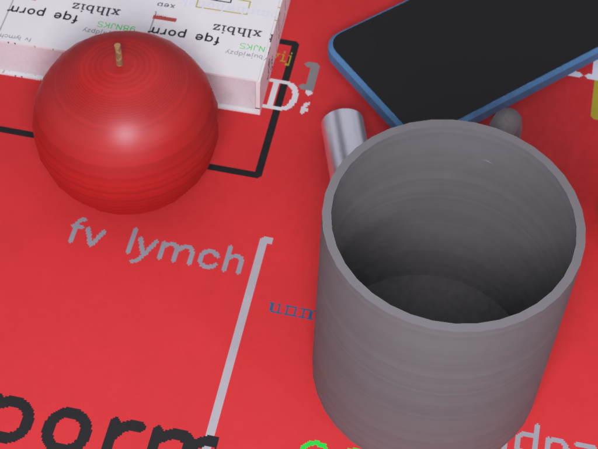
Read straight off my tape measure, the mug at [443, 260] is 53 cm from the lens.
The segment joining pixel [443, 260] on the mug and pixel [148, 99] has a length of 13 cm.
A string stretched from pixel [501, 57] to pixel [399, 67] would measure 4.6 cm.
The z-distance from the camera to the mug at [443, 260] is 53 cm.
